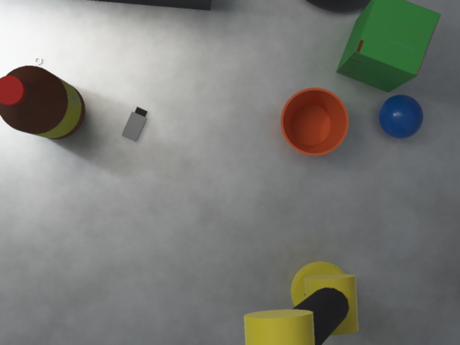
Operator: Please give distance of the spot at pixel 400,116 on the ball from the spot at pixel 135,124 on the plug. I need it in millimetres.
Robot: Just about 338 mm.
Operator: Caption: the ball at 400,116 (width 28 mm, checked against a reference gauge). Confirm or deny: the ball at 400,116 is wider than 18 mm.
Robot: Yes
